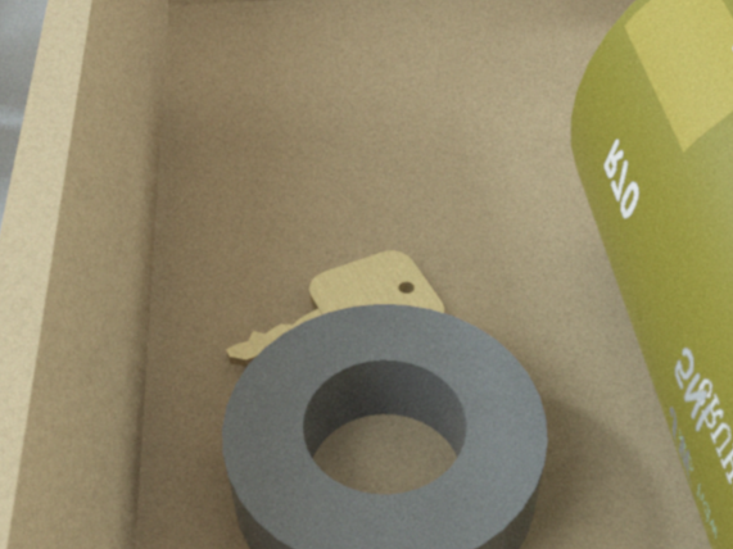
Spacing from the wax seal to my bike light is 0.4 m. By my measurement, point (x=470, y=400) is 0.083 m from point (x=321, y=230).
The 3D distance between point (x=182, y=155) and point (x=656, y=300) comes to 0.16 m.
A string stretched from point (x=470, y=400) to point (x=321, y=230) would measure 0.083 m.
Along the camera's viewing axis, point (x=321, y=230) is 0.279 m out.
